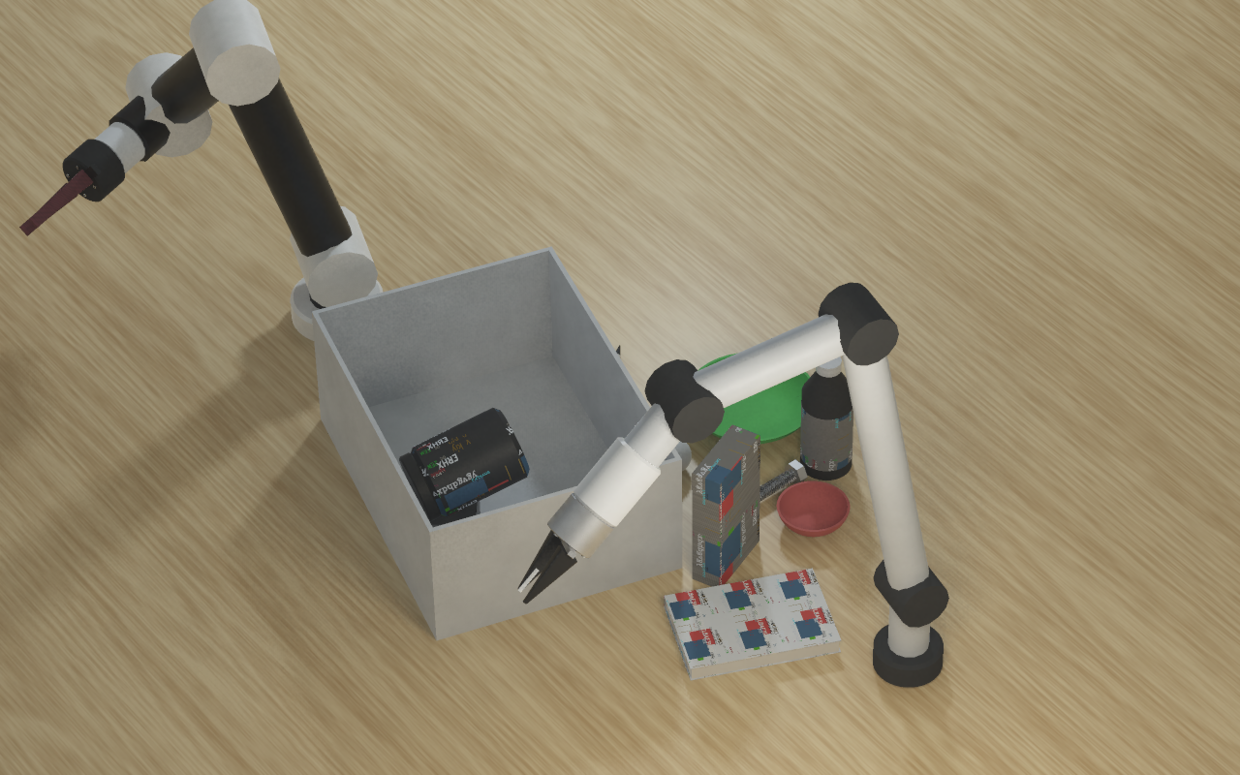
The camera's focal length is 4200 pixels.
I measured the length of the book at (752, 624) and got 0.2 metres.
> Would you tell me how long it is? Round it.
0.2 metres
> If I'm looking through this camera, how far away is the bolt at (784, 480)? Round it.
5.5 metres
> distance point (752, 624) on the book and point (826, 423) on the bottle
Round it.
0.3 metres
